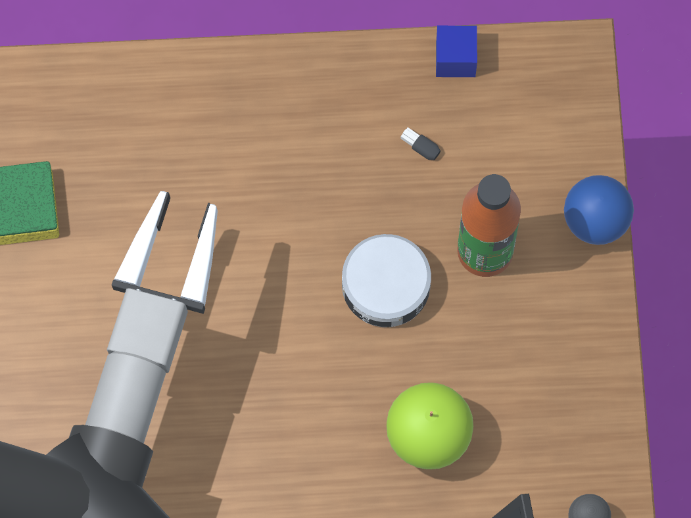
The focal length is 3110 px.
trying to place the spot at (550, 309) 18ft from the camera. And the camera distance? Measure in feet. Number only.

9.8

